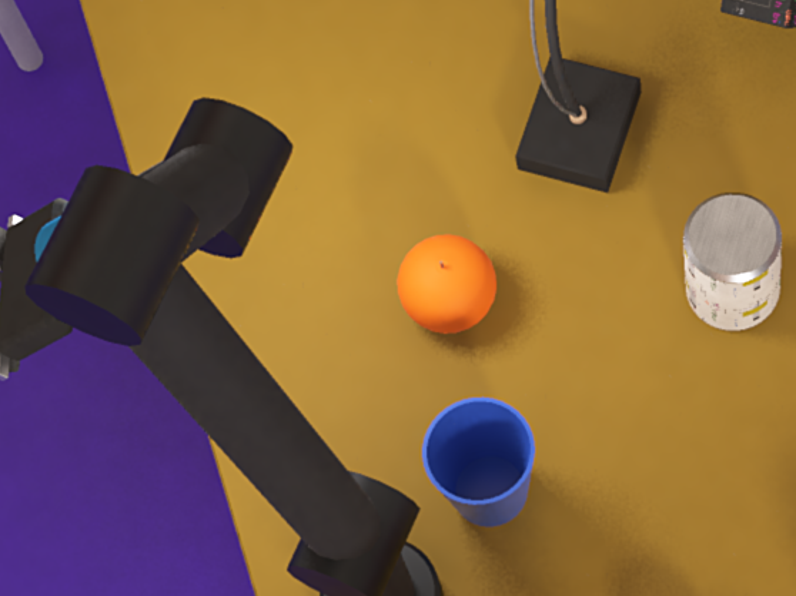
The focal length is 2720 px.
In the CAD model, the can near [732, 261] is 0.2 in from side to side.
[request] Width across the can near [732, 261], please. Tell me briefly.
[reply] That 0.2 in doesn't fit this picture. I'd estimate 0.2 ft.
